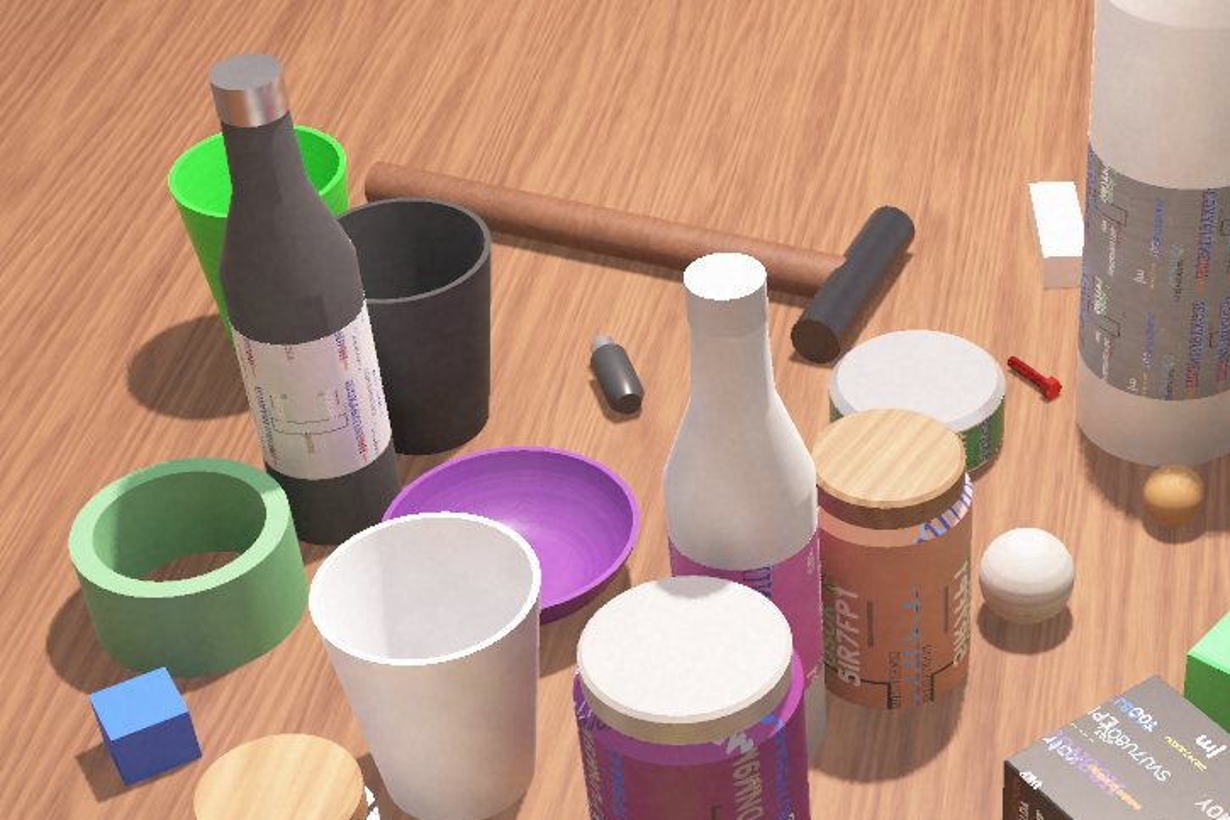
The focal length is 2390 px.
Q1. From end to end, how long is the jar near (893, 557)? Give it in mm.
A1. Approx. 129 millimetres

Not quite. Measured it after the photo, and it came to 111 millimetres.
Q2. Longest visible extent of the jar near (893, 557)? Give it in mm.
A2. 111 millimetres

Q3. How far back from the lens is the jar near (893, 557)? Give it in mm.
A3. Approx. 835 millimetres

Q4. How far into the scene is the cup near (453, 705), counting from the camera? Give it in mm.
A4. Approx. 804 millimetres

